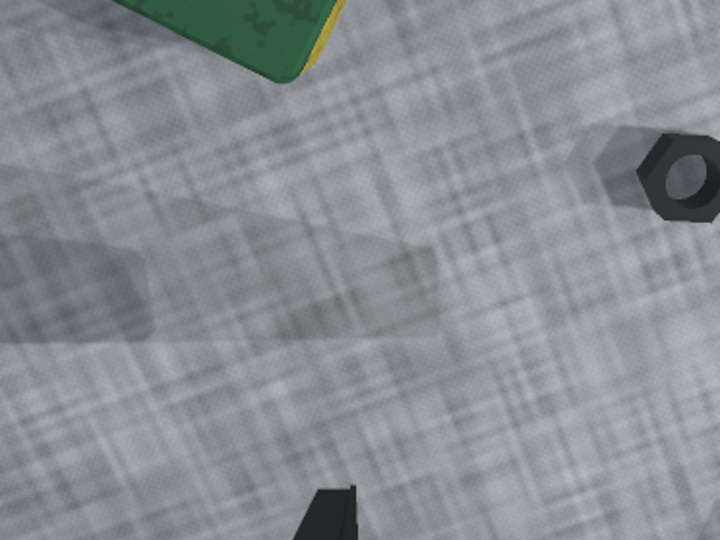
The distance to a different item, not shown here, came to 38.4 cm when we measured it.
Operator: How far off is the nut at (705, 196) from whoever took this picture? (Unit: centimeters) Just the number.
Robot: 17.3
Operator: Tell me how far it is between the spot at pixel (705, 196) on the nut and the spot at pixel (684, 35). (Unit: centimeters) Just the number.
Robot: 3.2
